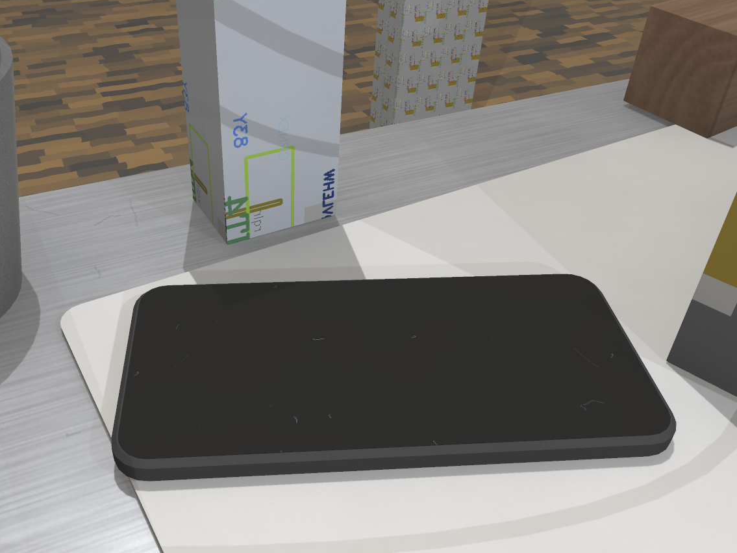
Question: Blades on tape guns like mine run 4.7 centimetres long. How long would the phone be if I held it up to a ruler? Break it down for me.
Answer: Depth ≈ 22.5 cm
Edges: (120, 385), (641, 359)
Size in pixels = √((641 - 120)² + (385 - 359)²) = 522 px
Focal length ≈ 770 px
Actual size = depth · size in pixels / focal length = 22.5 · 522 / 770 = 15.3 cm
